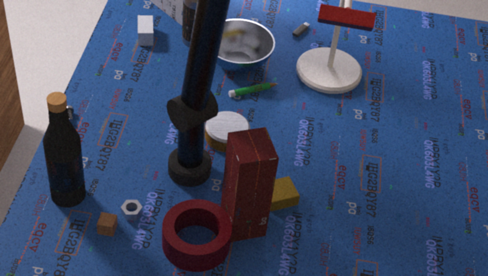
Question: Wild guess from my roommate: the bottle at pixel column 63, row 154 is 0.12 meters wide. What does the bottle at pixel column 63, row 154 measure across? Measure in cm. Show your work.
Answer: Depth: about 123.8 cm
Edge pixels: (44, 151), (81, 147)
Span in the image = sqrt((81 - 44)^2 + (151 - 147)^2) = 37 px
Focal length: about 770 px
Actual span = depth * span in the image / focal length = 123.8 * 37 / 770 = 5.9 cm
